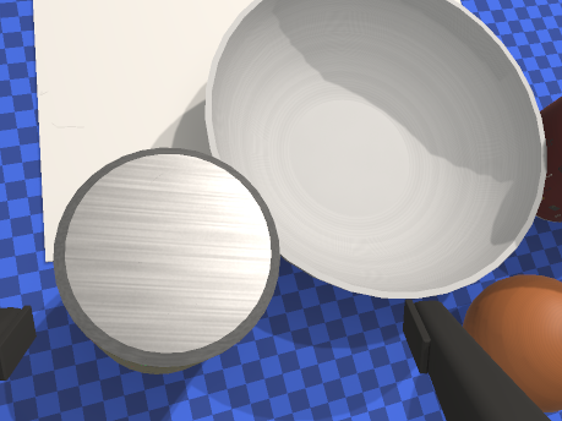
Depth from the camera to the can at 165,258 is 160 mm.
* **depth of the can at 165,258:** 160 mm
